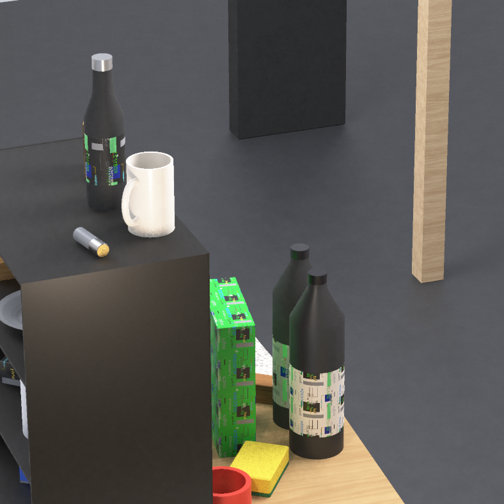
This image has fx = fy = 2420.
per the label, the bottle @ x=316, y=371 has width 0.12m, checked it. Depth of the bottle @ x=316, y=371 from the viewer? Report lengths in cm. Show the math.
True size: about 12.0 cm (as stated)
Opposite edges: (289, 363), (344, 363)
Size in pixels = 344 - 289 = 55 px
Depth = focal length * true size / size in pixels = 2420 * 12.0 / 55 = 528.0 cm
